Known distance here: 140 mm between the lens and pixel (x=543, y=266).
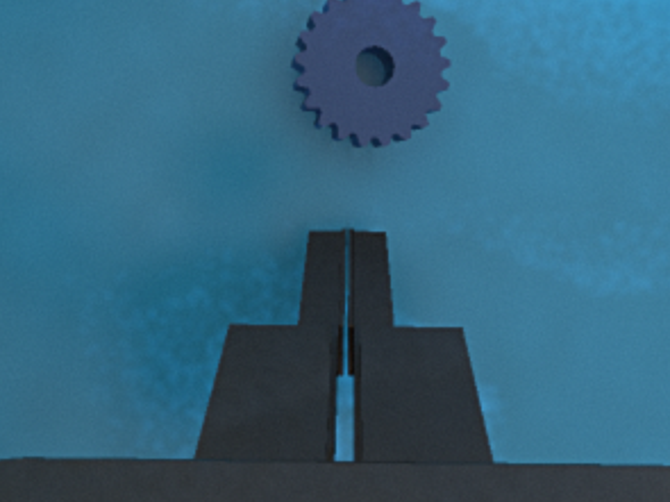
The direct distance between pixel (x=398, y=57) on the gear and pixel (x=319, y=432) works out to 76 mm.
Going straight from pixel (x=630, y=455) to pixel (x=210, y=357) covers 107 mm.
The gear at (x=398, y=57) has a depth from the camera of 119 mm.
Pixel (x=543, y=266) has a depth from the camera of 140 mm.
